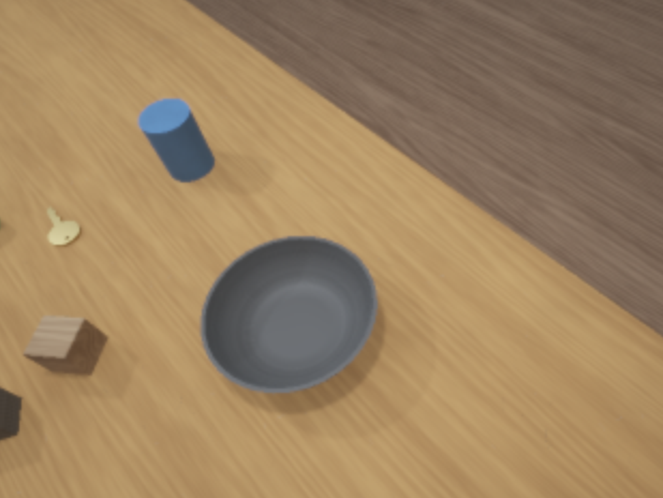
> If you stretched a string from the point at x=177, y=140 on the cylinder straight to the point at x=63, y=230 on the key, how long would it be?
From the point at x=177, y=140 on the cylinder to the point at x=63, y=230 on the key it is 13.2 centimetres.
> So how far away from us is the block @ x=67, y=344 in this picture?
Seen from the camera, the block @ x=67, y=344 lies at a depth of 37.5 centimetres.
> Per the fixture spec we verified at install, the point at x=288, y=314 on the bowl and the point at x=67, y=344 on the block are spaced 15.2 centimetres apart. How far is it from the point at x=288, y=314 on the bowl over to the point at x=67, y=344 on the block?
A straight line from the point at x=288, y=314 on the bowl to the point at x=67, y=344 on the block would be 15.2 centimetres long.
